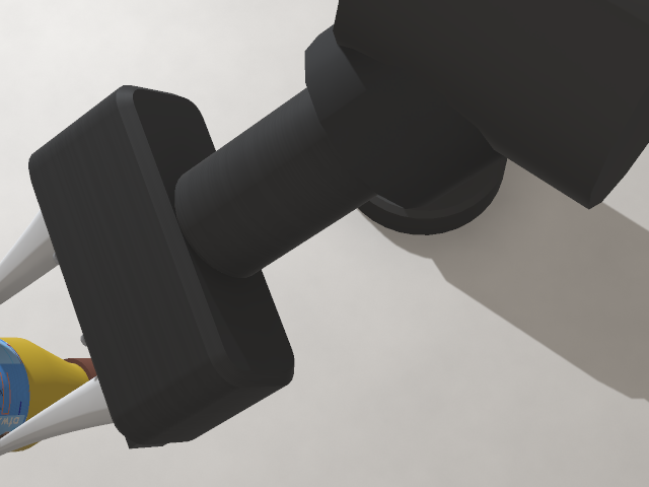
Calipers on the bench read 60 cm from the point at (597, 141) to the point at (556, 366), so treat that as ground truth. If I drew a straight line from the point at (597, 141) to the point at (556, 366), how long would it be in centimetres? 60 cm
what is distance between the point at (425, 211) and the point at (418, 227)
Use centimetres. About 1.9 cm
